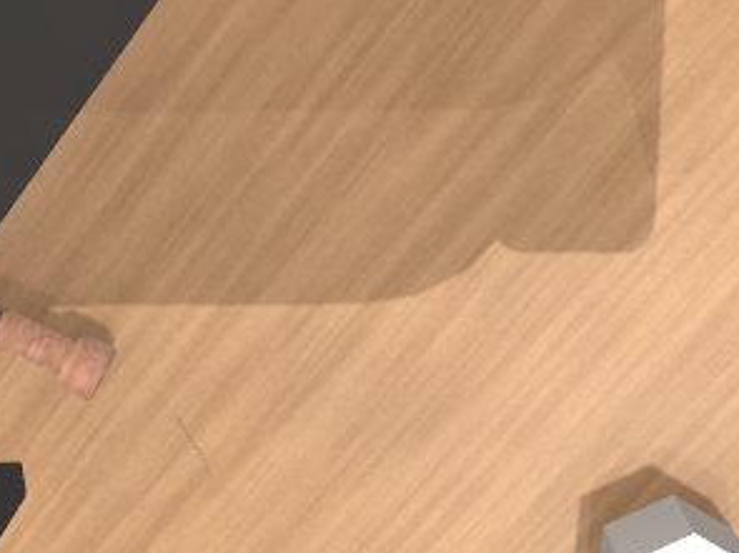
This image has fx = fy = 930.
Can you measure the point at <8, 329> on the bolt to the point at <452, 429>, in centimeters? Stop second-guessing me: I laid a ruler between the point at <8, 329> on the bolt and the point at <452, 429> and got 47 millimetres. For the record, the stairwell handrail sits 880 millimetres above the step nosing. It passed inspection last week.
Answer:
4.7 cm
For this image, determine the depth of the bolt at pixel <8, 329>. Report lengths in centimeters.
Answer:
9.4 cm
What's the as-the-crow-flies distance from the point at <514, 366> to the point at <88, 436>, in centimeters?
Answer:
4.7 cm
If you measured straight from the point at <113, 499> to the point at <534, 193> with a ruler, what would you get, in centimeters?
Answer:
5.7 cm
